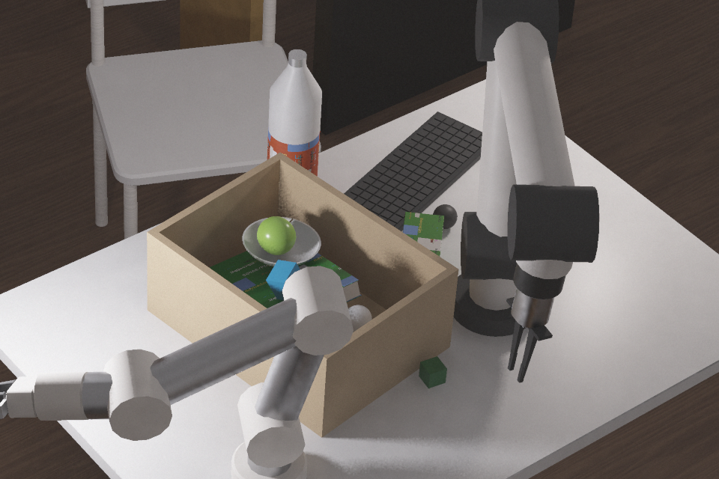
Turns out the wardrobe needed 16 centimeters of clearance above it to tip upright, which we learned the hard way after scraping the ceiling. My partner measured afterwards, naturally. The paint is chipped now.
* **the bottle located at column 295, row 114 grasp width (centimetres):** 9
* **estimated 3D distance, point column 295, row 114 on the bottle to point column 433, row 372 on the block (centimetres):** 51
